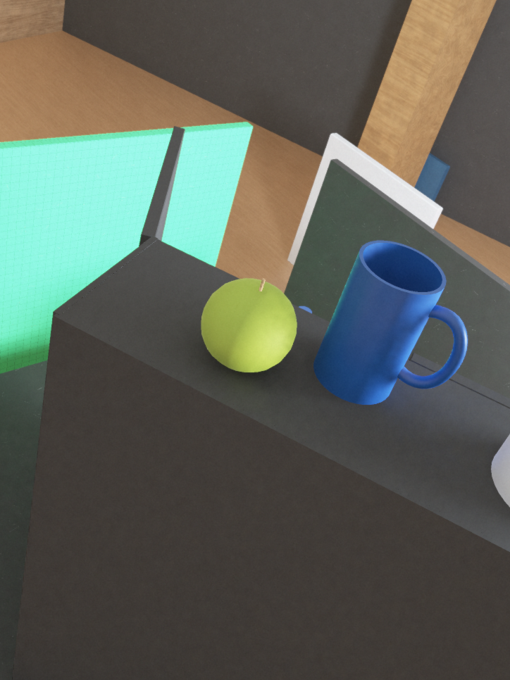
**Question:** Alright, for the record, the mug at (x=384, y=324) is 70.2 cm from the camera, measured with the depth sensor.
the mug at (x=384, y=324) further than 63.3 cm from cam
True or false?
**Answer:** True.

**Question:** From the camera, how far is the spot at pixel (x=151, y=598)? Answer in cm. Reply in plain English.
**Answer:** The spot at pixel (x=151, y=598) has a depth from the camera of 94 cm.

